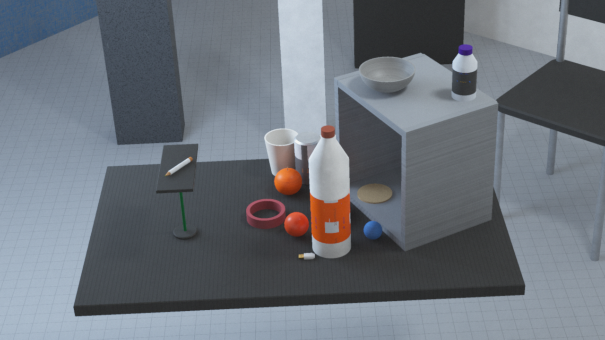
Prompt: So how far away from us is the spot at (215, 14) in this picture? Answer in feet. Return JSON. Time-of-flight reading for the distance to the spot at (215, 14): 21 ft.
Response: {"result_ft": 21}

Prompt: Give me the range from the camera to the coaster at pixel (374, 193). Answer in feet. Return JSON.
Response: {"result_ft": 10.3}

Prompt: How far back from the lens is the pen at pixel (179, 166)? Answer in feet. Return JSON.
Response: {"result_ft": 9.6}

